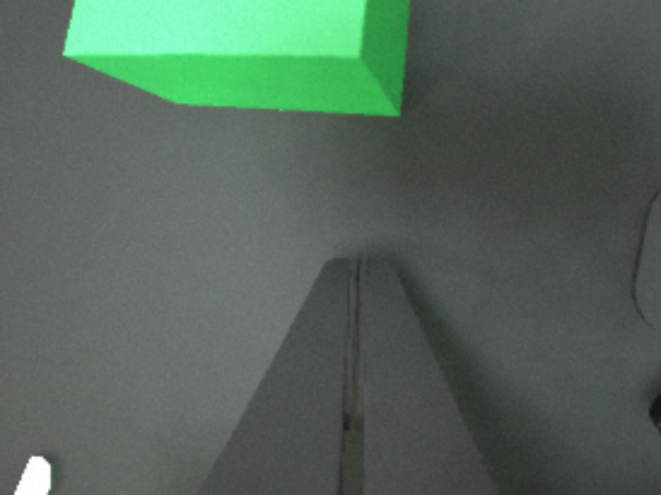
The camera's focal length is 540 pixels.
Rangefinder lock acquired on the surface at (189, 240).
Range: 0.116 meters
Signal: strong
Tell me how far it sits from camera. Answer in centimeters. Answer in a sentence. That's 11.6 cm.
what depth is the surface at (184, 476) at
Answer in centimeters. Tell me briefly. Depth: 11.9 cm.
